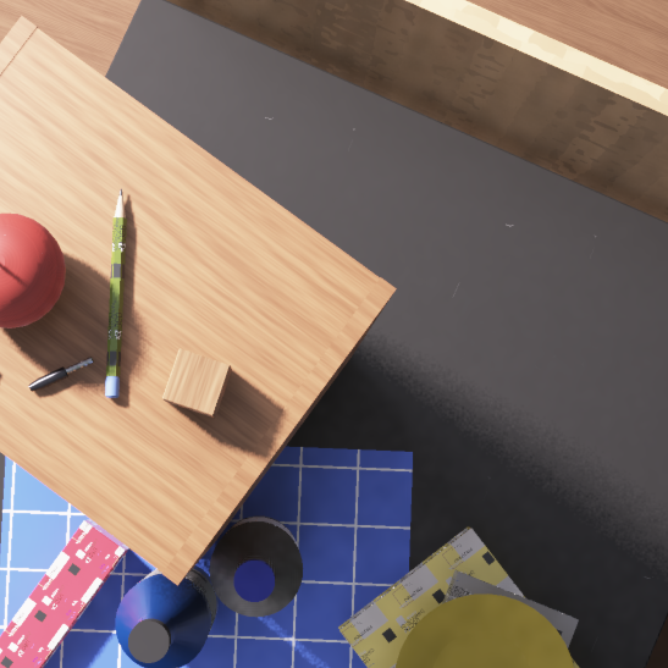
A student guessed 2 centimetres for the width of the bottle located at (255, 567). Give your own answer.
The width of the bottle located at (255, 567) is 7.3 centimetres.
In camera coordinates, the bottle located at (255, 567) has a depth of 94.7 centimetres.
